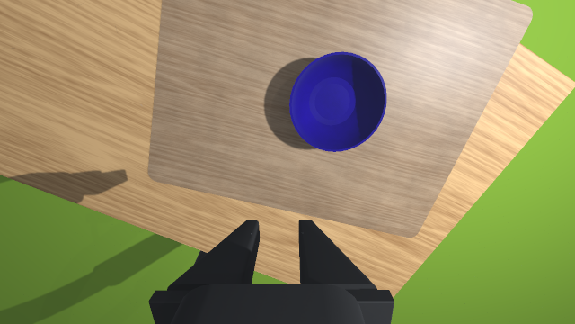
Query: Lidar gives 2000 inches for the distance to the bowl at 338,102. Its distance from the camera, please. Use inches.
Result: Roughly 14.3 inches. The 2000 inches figure must have the wrong number or unit.
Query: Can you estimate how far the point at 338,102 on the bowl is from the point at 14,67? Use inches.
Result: Roughly 18.2 inches.
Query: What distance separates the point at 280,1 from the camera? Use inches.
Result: Roughly 12.6 inches.
